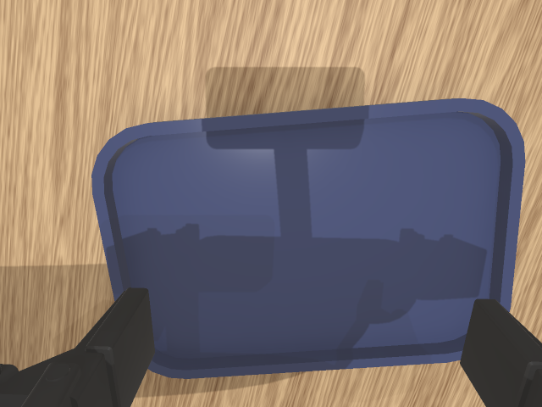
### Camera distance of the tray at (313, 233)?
approx. 18.6 centimeters

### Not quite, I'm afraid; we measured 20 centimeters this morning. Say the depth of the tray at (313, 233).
20 centimeters

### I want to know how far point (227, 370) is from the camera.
approx. 21.1 centimeters

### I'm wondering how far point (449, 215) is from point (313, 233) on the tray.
approx. 7.3 centimeters

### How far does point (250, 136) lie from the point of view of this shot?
approx. 18.7 centimeters

